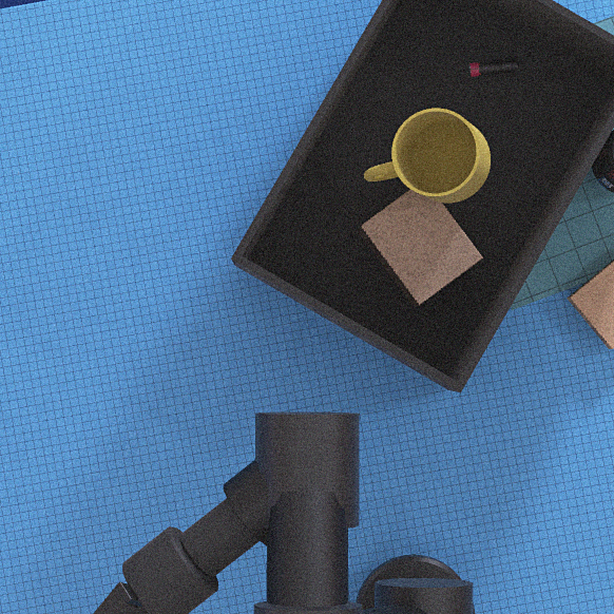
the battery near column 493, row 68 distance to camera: 2.32 meters
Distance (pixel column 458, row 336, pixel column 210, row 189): 0.3 meters
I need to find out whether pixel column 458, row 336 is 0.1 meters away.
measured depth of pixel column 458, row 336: 2.33 meters
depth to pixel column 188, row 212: 2.34 meters
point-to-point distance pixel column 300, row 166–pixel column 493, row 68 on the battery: 0.23 meters
